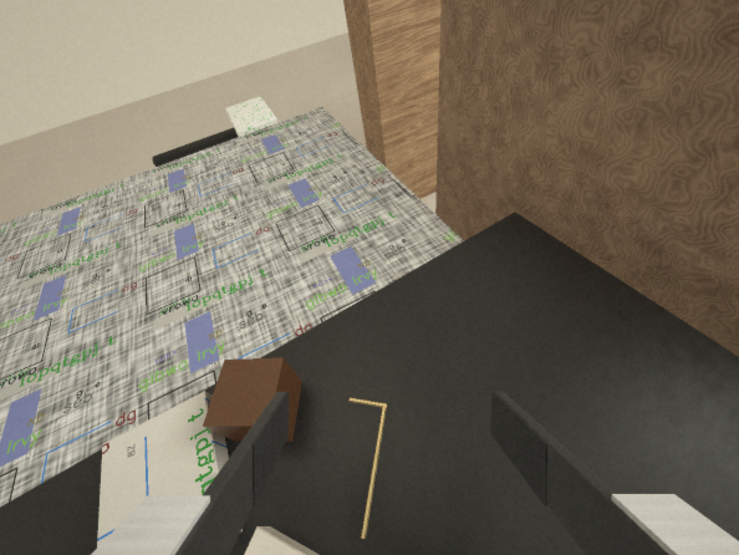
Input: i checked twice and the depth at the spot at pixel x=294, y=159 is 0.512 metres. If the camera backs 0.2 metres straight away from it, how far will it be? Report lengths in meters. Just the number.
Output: 0.712
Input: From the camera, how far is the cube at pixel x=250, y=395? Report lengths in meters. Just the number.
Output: 0.225
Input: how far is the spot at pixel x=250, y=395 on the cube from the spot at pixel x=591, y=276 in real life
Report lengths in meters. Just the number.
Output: 0.313
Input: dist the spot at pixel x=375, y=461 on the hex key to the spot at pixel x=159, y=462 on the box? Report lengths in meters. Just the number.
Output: 0.155
